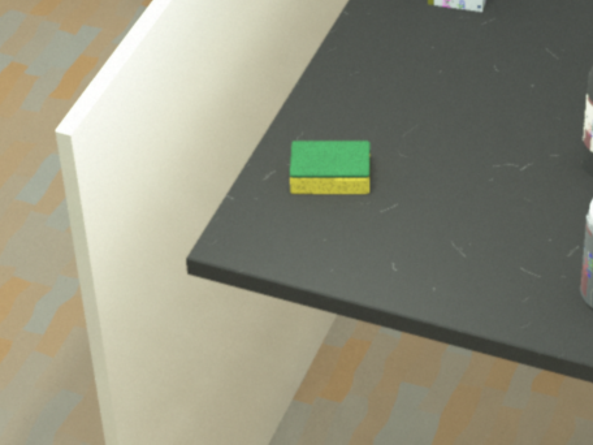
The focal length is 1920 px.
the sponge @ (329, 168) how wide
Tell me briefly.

The sponge @ (329, 168): about 0.07 m.

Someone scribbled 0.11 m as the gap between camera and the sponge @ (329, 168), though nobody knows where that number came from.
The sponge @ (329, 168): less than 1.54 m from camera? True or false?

False.

